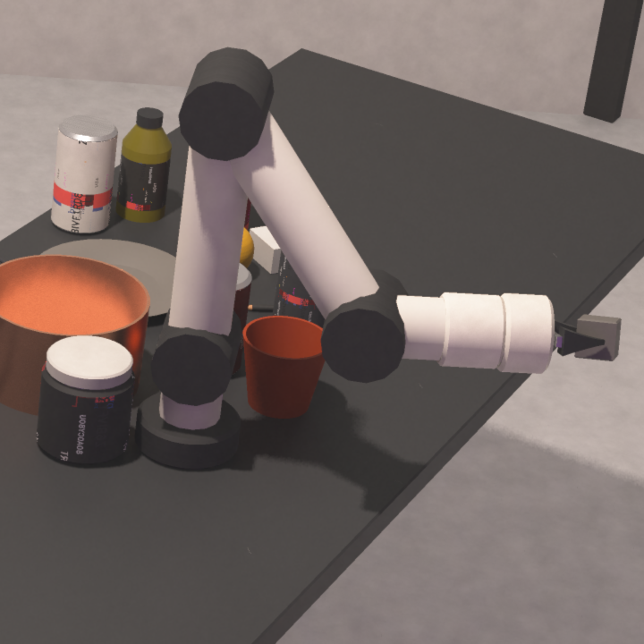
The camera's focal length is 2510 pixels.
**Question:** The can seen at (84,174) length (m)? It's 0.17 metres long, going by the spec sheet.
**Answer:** 0.17

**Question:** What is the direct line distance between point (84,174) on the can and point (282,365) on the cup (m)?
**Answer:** 0.55

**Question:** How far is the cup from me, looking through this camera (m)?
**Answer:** 3.19

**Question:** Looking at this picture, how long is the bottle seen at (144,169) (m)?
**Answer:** 0.17

